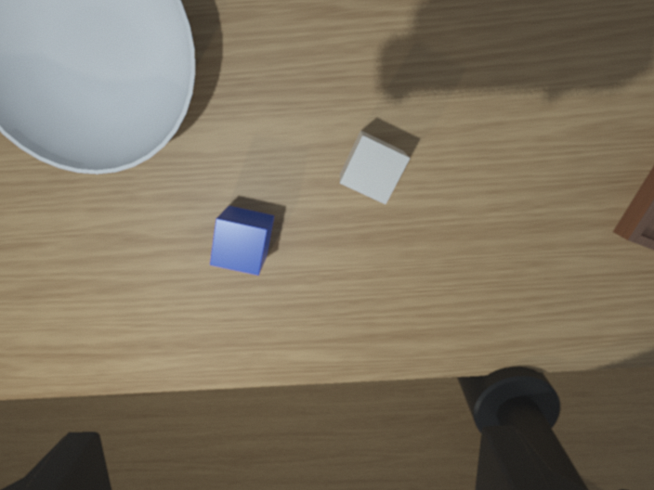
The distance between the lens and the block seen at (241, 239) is 388 millimetres.
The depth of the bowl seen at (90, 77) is 385 millimetres.
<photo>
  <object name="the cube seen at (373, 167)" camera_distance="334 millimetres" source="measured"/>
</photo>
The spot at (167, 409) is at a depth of 1498 millimetres.
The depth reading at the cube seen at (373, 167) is 334 millimetres.
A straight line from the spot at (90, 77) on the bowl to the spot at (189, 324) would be 228 millimetres long.
